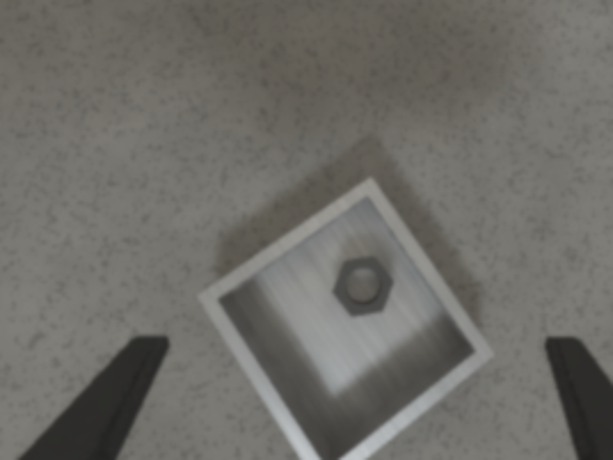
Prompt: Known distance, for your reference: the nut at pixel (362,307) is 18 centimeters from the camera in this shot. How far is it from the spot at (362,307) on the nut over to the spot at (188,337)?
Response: around 6.4 centimeters

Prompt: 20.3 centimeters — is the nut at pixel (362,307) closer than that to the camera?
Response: yes

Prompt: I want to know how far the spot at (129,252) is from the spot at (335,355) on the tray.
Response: around 8.4 centimeters

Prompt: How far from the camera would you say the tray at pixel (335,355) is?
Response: around 19.1 centimeters

